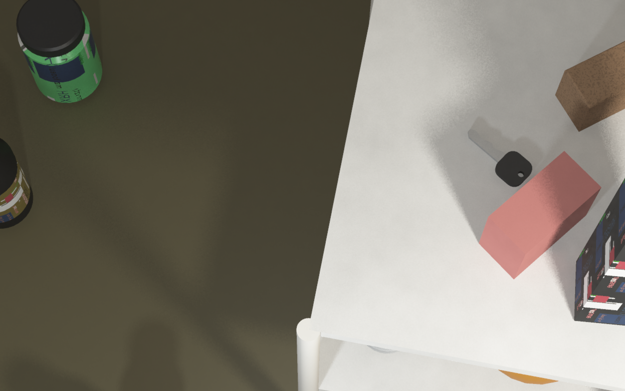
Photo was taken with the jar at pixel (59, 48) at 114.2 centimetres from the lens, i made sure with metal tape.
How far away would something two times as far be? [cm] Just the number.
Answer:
228.4
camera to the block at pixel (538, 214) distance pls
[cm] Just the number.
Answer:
81.4
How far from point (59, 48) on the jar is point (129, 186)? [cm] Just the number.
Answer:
14
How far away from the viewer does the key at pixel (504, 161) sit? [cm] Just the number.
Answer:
87.4
